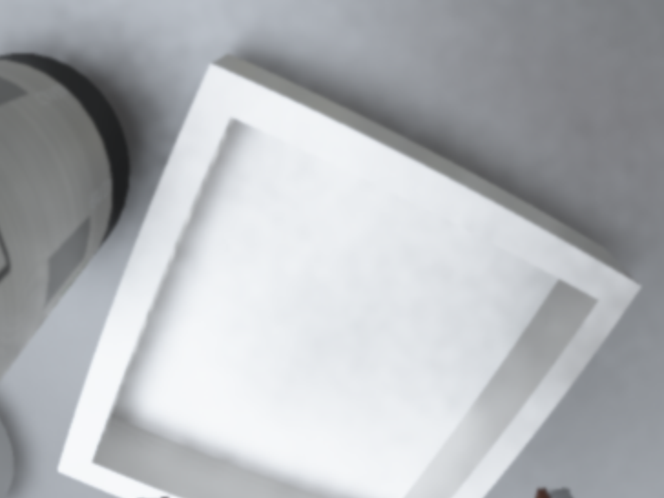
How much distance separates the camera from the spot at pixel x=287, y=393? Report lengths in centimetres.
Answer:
16.4 cm
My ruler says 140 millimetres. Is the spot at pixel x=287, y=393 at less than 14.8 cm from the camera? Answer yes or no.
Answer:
yes
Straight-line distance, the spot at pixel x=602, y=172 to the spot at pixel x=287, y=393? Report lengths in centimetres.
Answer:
8.1 cm
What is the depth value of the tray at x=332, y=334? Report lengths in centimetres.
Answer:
13.5 cm
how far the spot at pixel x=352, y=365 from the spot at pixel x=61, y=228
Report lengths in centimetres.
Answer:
7.1 cm
